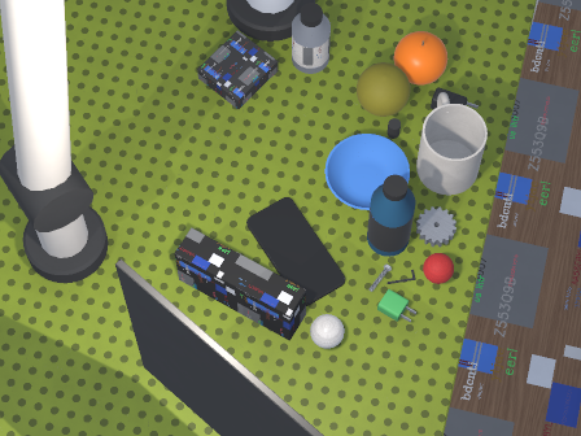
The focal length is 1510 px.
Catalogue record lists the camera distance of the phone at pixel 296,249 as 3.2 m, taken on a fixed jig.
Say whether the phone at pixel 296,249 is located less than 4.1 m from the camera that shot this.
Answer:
yes
